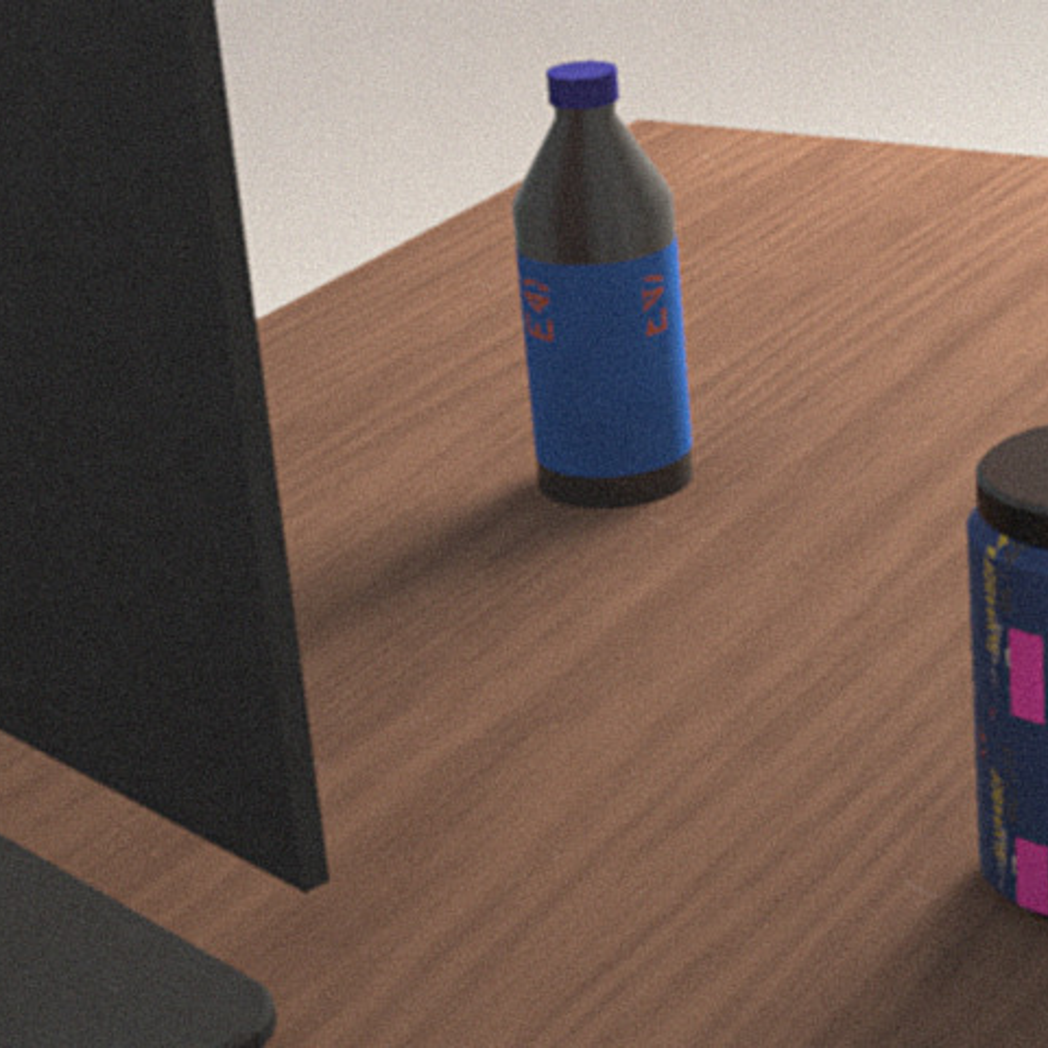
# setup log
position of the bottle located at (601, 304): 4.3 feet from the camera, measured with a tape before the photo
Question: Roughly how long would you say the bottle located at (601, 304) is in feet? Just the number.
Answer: 0.6

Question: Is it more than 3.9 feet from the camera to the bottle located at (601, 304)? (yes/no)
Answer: yes

